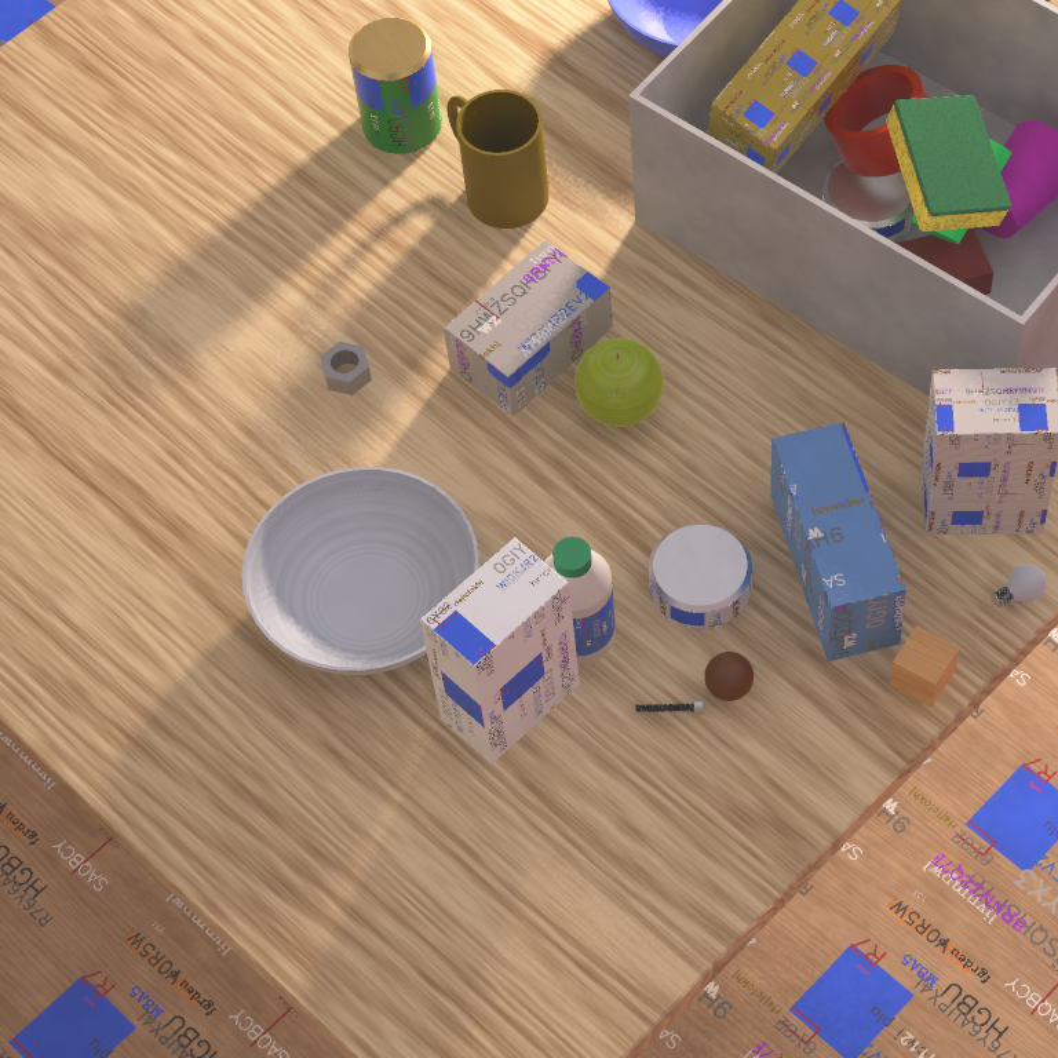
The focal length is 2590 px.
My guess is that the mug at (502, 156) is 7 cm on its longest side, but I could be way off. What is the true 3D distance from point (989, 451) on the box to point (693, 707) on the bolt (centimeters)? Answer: 31 cm
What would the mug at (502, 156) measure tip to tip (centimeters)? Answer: 12 cm
